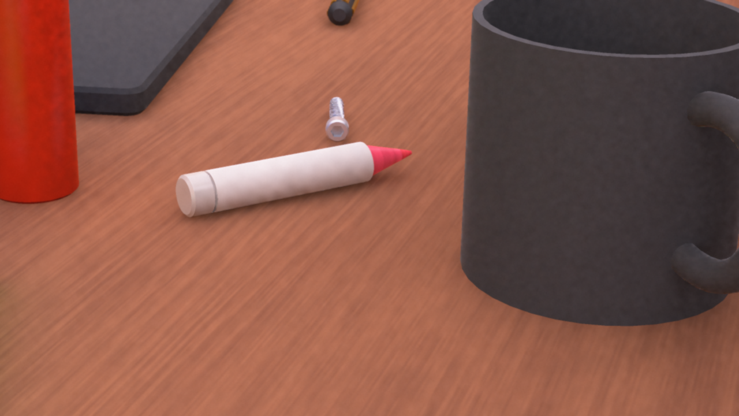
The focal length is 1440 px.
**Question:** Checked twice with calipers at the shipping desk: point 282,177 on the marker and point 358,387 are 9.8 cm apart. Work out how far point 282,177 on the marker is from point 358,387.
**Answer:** 9.8 cm

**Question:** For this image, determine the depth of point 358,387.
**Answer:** 28.3 cm

